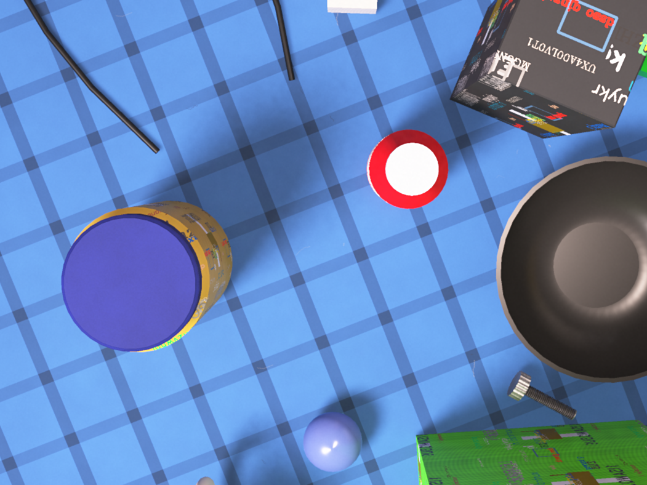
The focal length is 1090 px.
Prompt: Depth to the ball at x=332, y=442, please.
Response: 28 inches.

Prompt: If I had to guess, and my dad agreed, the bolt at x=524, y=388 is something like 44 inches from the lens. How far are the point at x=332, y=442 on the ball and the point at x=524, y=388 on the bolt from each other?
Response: 5.3 inches.

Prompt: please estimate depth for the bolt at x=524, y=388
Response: 28.6 inches.

